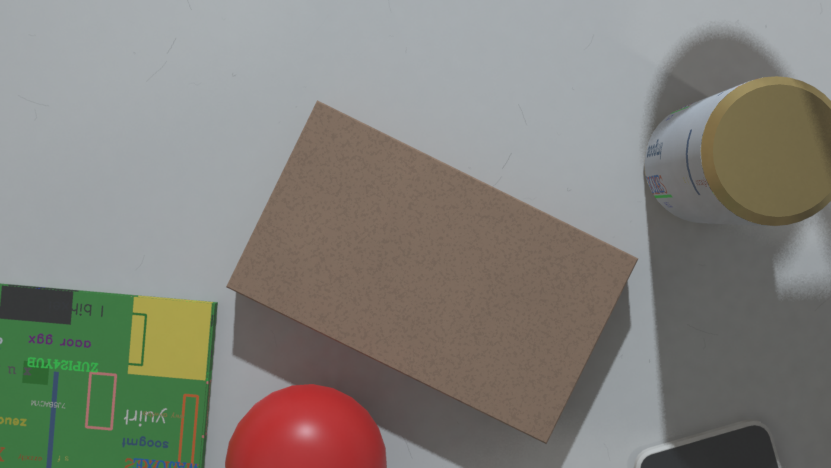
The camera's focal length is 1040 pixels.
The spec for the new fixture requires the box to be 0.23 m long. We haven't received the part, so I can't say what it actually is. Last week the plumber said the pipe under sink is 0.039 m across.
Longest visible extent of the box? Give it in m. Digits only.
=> 0.19
